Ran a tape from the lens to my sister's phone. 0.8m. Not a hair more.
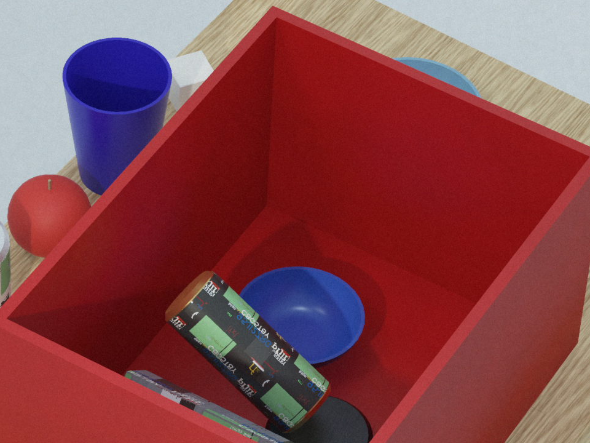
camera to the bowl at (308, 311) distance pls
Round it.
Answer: 2.9m
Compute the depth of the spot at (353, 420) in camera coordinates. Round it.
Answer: 2.7m
